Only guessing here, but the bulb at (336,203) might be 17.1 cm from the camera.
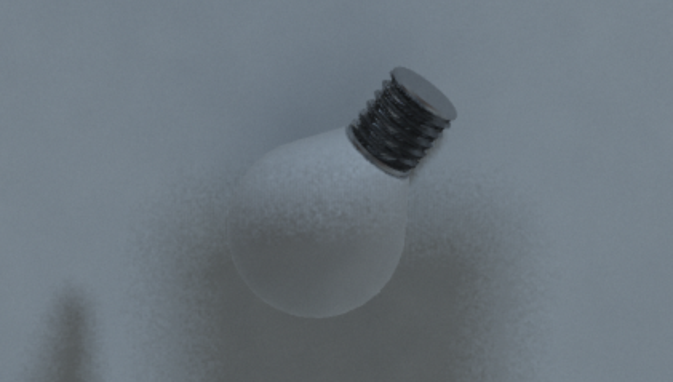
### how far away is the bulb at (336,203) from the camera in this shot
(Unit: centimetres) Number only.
12.5

